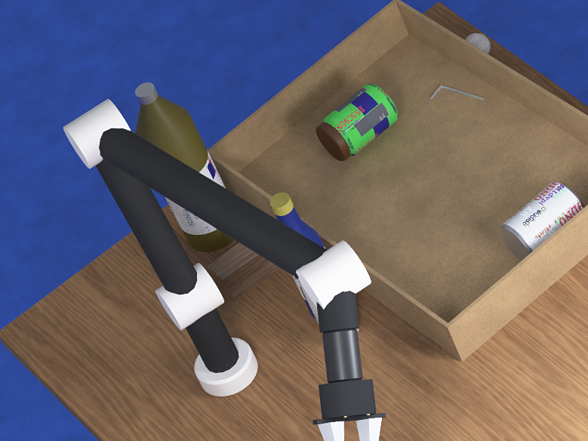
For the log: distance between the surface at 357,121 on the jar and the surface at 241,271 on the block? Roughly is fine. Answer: 1 foot
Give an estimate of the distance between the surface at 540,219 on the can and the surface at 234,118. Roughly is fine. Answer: 6 feet
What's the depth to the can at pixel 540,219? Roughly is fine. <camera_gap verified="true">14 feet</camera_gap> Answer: 14 feet
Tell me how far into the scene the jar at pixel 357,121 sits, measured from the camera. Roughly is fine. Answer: 15 feet
